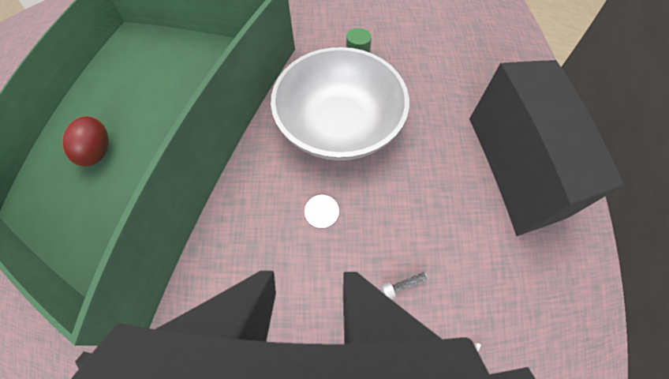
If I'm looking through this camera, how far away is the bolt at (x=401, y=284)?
That's 20.6 centimetres.
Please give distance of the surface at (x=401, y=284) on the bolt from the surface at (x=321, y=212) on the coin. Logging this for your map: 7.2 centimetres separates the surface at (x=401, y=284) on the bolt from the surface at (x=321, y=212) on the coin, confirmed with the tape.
It comes to 7.2 centimetres.
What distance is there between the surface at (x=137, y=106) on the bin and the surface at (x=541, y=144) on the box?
I get 31.9 centimetres.
